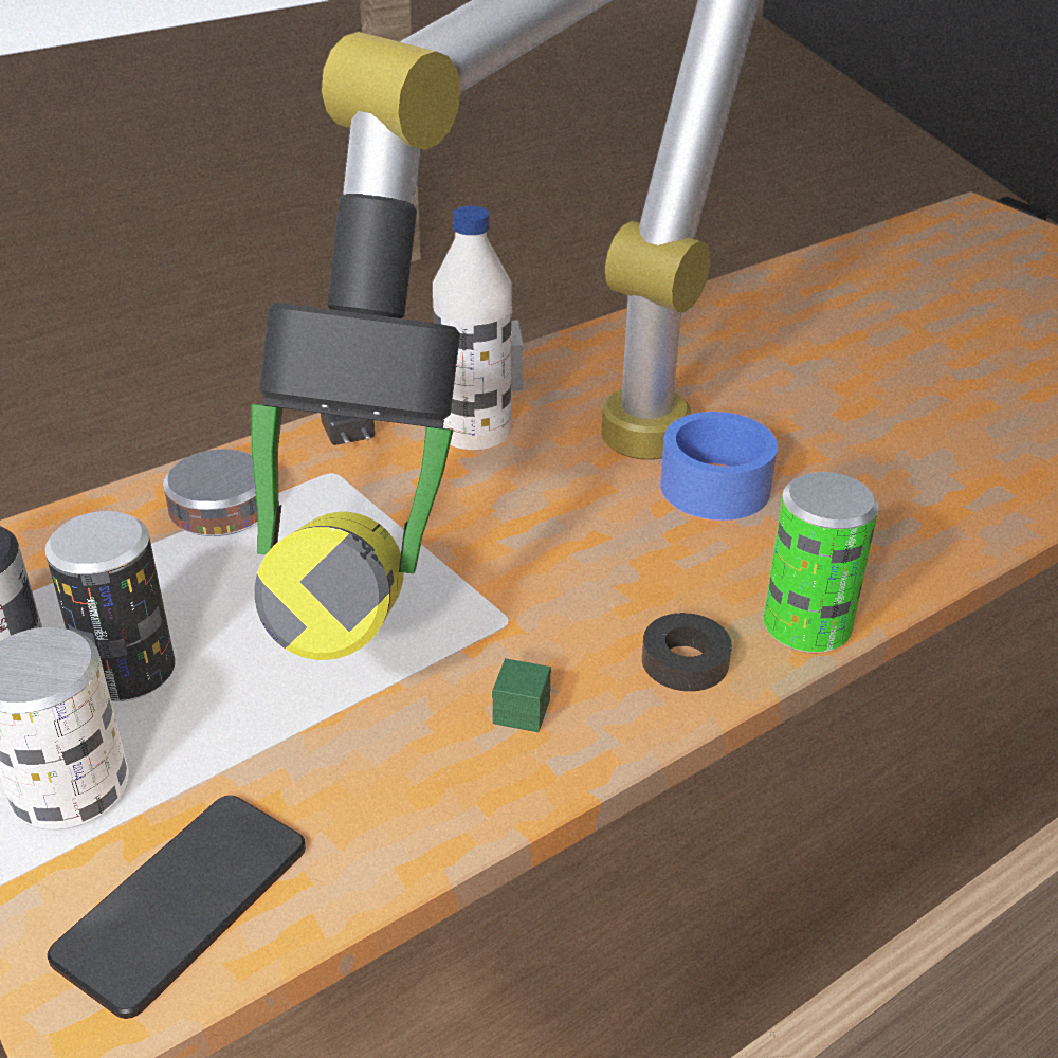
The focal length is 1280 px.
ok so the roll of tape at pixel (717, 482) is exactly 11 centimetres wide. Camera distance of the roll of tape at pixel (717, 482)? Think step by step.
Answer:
Real size ≈ 11.0 cm (as stated)
Edge pixels: (662, 459), (773, 472)
Apparent size = √((773 - 662)² + (472 - 459)²) = 112 px
Distance from the camera = focal length × real size / apparent size = 1280 × 11.0 / 112 = 125.7 cm
